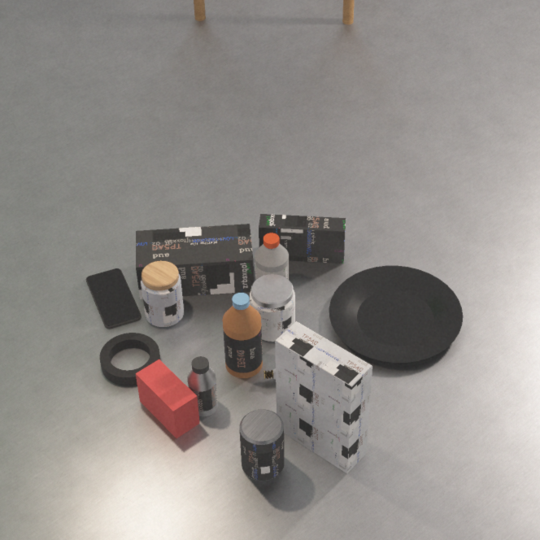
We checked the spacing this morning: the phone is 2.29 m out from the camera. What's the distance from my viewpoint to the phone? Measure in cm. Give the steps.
Depth = 229.0 cm (given)
Answer: 229.0 cm
